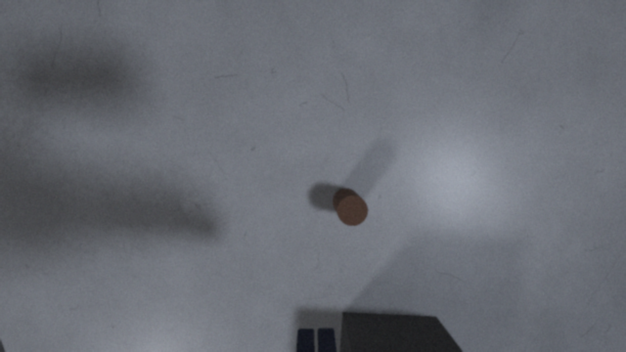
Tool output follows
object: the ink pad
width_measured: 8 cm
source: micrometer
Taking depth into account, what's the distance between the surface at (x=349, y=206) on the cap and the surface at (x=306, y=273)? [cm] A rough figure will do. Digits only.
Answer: 6
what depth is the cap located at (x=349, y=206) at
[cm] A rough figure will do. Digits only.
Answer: 19
